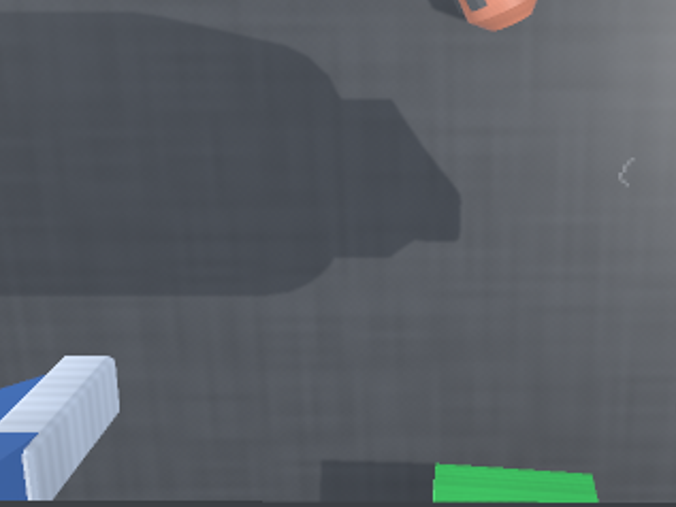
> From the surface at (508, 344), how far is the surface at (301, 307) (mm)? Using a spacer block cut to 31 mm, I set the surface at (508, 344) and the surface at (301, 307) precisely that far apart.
31 mm
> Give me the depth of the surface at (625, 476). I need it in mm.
139 mm
